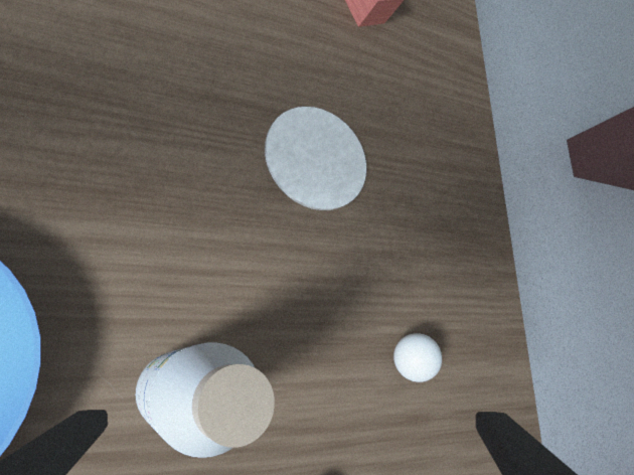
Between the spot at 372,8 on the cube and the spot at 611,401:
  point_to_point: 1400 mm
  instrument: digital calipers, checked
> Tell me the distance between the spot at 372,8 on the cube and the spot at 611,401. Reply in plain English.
1400 mm, going by the figure you gave.
